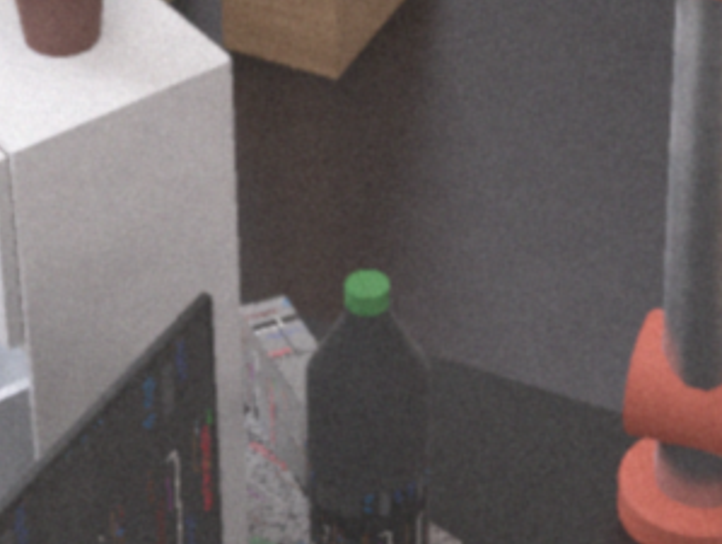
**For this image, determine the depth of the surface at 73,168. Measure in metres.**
roughly 2.26 m

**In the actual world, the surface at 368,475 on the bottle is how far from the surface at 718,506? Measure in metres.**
roughly 0.32 m

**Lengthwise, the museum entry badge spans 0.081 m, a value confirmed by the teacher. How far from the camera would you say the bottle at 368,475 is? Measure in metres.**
roughly 2.47 m

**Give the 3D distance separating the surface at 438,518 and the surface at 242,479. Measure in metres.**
roughly 0.22 m

